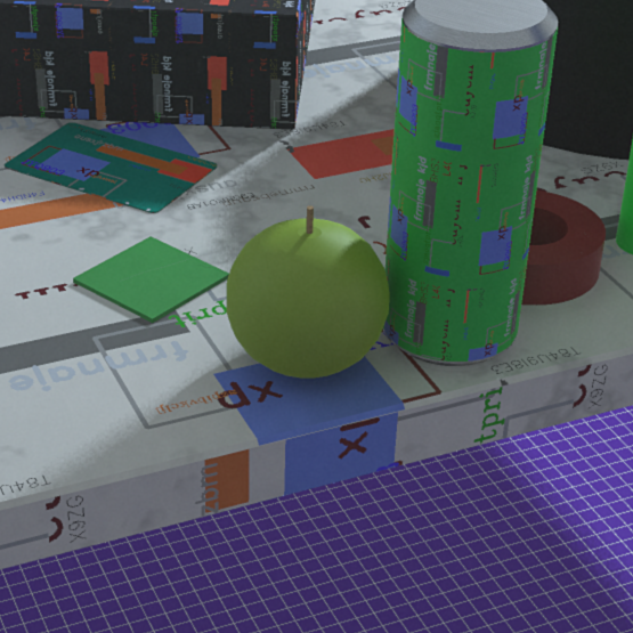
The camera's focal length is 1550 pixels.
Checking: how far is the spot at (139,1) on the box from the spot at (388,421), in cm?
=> ~27.2 cm
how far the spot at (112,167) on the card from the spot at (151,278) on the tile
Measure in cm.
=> ~10.3 cm
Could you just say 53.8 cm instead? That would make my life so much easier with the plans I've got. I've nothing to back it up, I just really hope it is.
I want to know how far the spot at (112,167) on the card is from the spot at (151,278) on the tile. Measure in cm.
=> ~10.3 cm
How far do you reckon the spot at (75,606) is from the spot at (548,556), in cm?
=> ~50.3 cm
